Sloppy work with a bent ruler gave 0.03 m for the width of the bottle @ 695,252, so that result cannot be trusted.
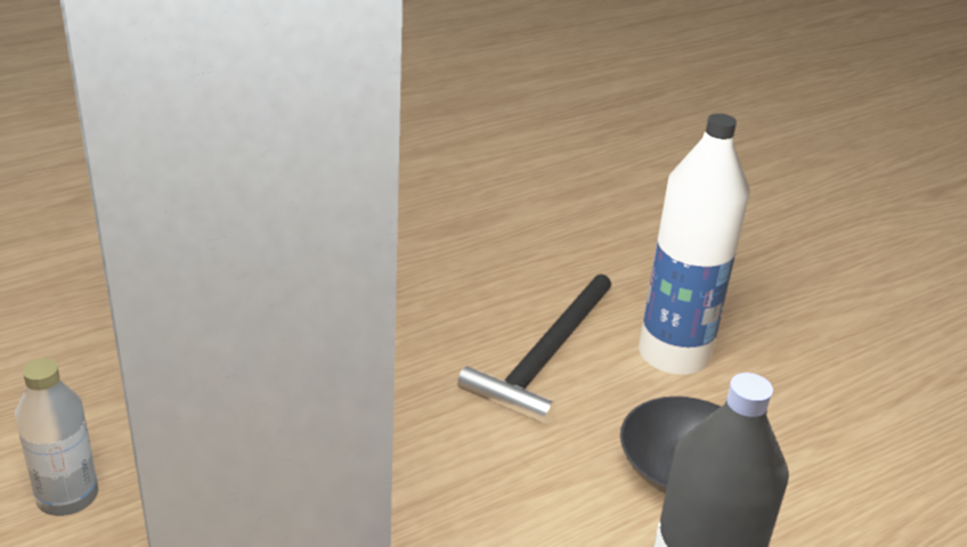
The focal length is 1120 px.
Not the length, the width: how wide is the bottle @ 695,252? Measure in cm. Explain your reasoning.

Distance from the camera ≈ 123.6 cm
Edge pixels: (658, 234), (735, 251)
Span in pixels = √((735 − 658)² + (251 − 234)²) = 79 px
Real span = distance from the camera × span in pixels / focal length = 123.6 × 79 / 1120 = 8.7 cm
